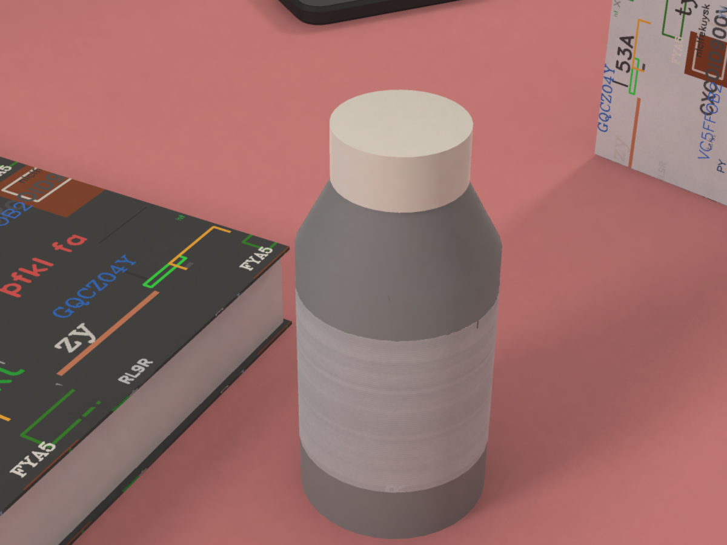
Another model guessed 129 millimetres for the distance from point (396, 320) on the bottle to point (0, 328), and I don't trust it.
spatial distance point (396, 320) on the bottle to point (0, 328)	115 millimetres
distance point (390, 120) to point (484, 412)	75 millimetres
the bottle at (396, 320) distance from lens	283 millimetres
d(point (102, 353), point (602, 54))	282 millimetres
